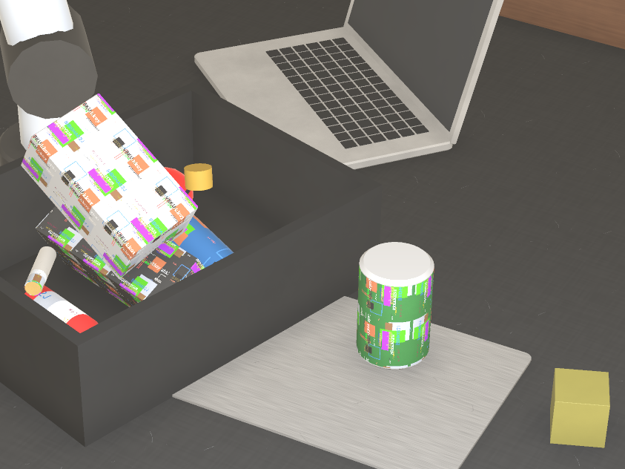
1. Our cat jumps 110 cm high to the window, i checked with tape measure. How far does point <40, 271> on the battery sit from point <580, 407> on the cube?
56 cm.
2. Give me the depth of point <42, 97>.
197 cm.
